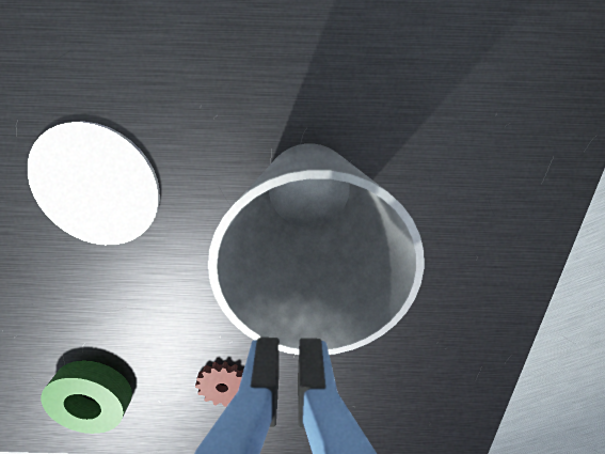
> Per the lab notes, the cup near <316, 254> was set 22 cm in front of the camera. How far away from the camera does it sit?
22 cm.
